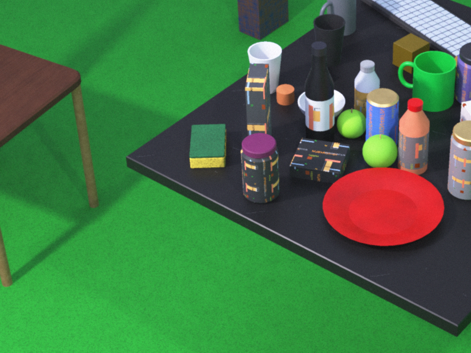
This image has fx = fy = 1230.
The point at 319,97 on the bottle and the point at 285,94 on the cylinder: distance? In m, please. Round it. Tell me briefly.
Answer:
Close to 0.2 metres.
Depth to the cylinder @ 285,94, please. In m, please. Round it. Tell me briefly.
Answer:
Roughly 2.7 metres.
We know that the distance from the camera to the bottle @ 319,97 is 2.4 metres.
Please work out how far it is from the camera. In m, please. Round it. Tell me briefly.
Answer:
From what you told me, 2.4 metres.
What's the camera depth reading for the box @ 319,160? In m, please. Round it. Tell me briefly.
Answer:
2.4 metres from the camera.
